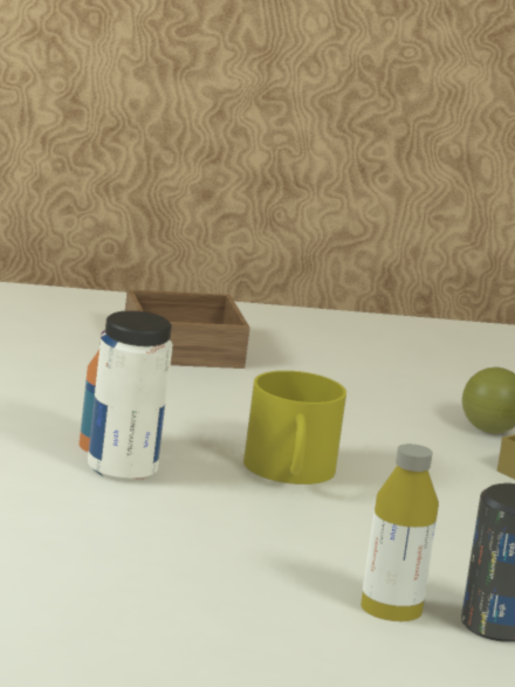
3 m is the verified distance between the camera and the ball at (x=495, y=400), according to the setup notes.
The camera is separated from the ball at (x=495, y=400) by 3 m.
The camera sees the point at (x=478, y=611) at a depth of 2.6 m.
